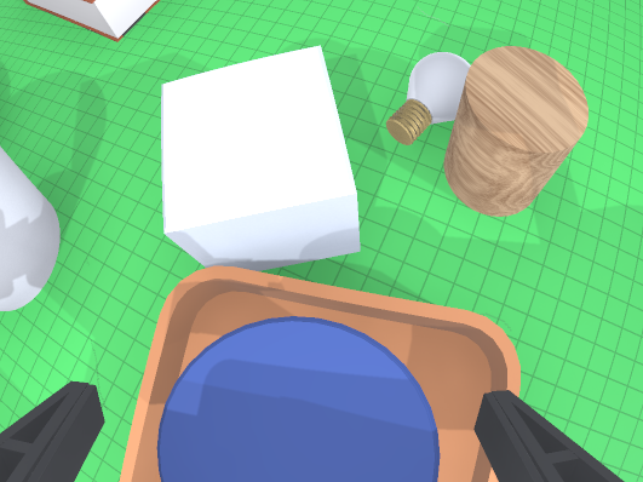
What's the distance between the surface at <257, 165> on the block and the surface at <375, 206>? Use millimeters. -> around 68 millimetres
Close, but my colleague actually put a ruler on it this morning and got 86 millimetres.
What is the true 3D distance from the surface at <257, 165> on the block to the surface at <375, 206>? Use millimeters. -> 86 millimetres
